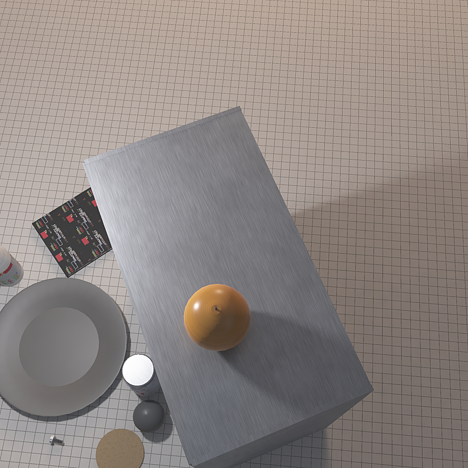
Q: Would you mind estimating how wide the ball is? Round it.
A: About 2 inches
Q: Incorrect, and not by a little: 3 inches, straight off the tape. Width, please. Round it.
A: 3 inches
